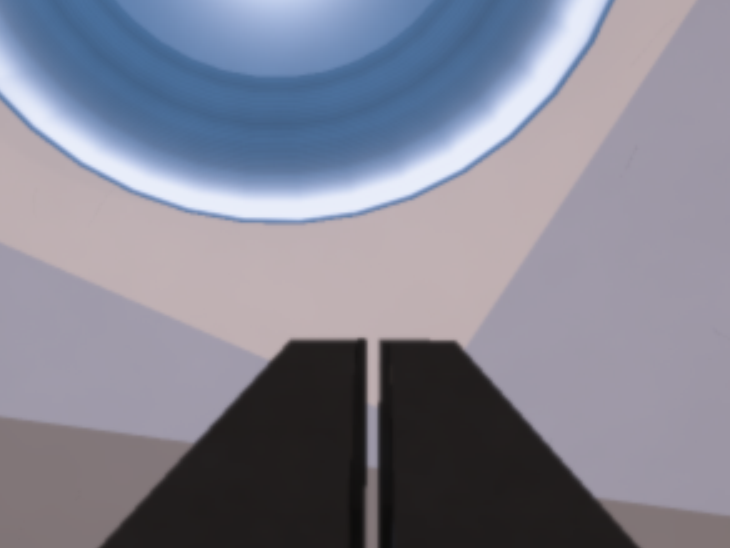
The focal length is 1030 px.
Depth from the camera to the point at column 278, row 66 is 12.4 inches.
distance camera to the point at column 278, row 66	12.4 inches
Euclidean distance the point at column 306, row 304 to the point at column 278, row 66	3.4 inches
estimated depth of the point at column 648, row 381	14.7 inches
